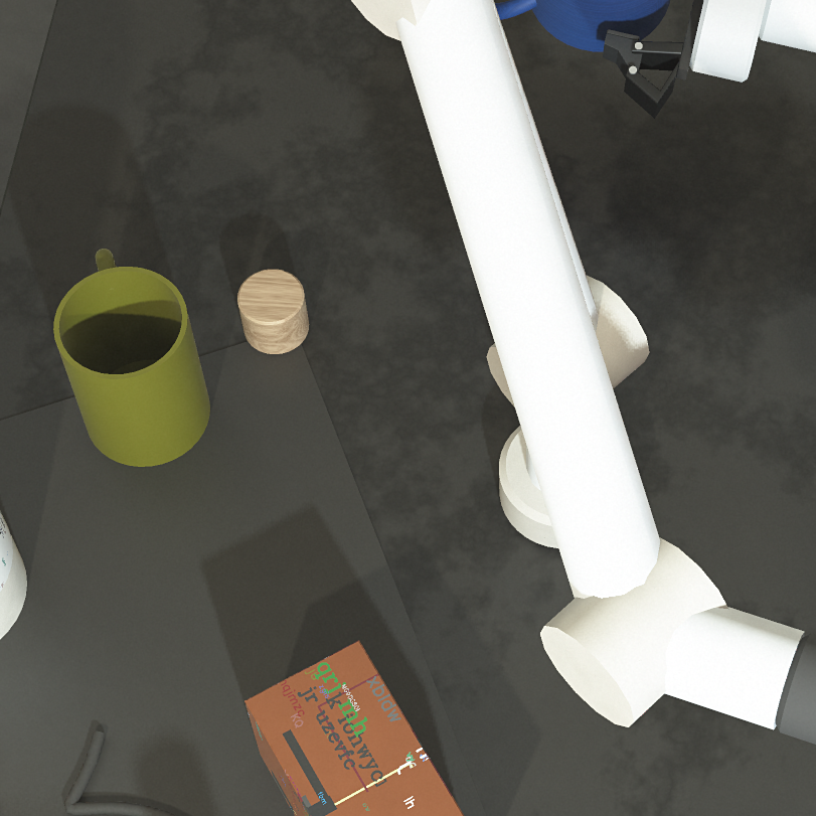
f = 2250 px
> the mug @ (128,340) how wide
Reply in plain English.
Roughly 0.07 m.
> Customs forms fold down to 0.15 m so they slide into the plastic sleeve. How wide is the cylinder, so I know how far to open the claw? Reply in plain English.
Maybe 0.04 m.
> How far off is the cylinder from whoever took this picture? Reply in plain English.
1.31 m from the camera.
